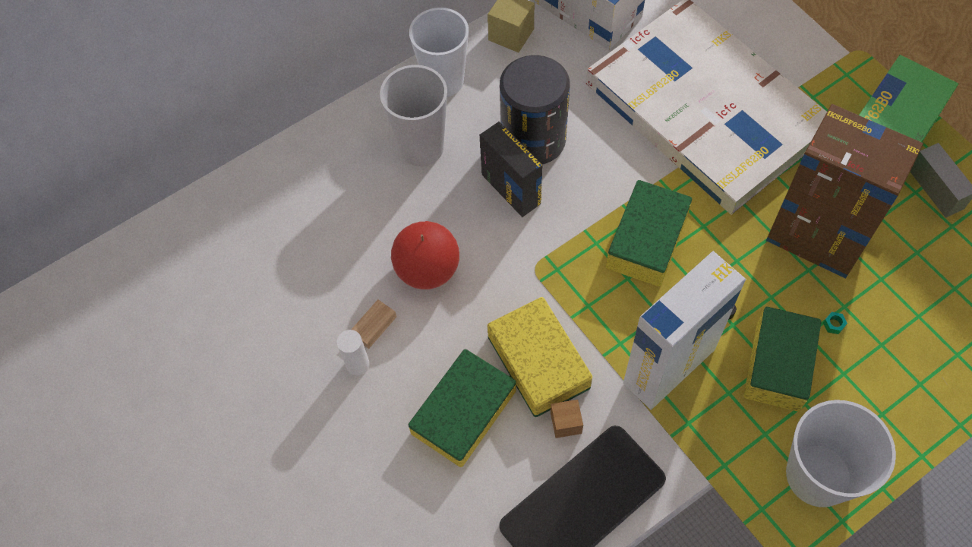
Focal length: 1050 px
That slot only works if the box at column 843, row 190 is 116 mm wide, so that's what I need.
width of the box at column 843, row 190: 90 mm.
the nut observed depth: 1069 mm.
